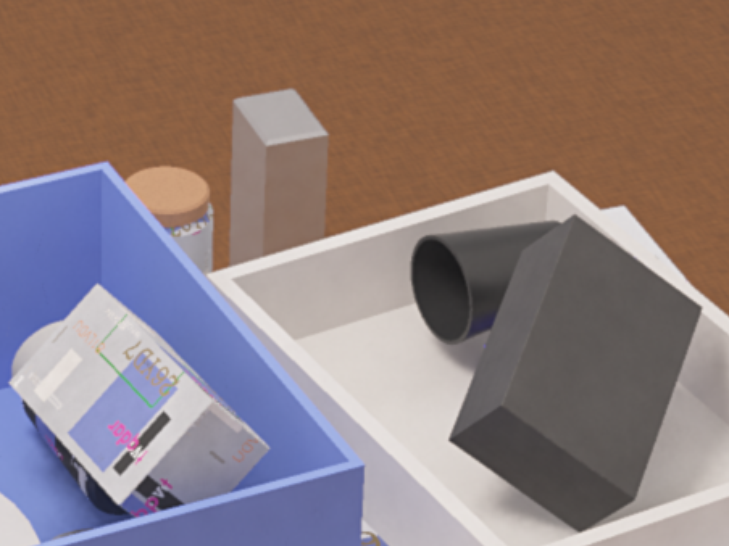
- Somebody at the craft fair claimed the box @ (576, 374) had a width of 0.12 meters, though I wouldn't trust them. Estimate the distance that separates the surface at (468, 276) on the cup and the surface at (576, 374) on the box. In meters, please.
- 0.16 meters
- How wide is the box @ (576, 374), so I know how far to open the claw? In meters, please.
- 0.13 meters
